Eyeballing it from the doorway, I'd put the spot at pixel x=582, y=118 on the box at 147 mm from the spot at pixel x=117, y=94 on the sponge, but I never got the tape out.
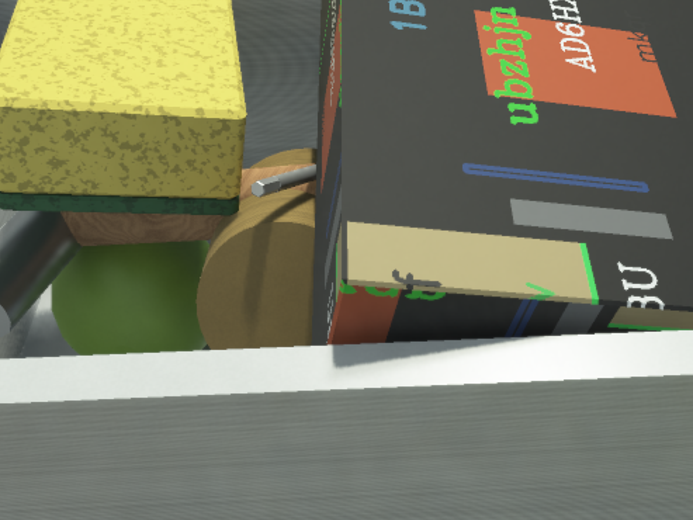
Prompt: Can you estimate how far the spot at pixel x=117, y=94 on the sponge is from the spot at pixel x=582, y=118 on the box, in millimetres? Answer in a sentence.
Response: My estimate is 138 mm.

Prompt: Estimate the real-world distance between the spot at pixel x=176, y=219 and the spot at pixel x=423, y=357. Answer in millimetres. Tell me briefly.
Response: Around 159 mm.

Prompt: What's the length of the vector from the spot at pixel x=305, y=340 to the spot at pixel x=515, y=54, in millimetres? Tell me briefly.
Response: Somewhere around 108 mm.

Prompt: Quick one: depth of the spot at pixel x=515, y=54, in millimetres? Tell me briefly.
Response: Close to 232 mm.

